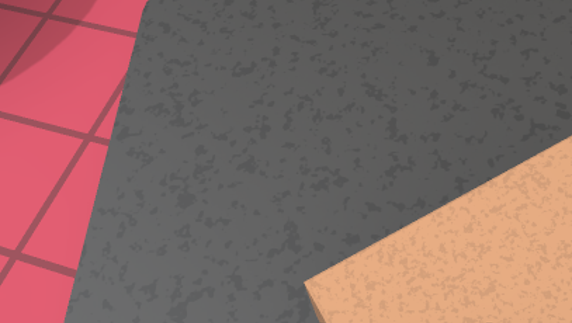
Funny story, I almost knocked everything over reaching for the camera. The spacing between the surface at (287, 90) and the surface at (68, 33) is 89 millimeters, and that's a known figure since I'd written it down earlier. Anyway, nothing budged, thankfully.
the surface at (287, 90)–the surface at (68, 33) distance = 89 millimeters.
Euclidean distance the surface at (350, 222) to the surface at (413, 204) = 19 millimeters.
